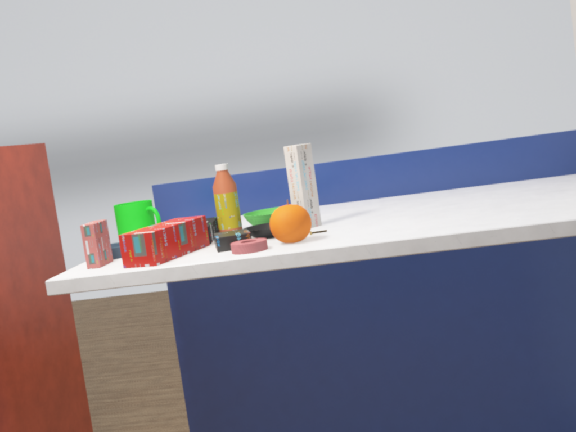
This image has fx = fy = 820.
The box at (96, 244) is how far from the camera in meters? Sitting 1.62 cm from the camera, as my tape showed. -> About 1.62 m, going by the photo. Is 1.62 cm a typo?
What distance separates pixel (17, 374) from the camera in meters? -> ~2.05 m
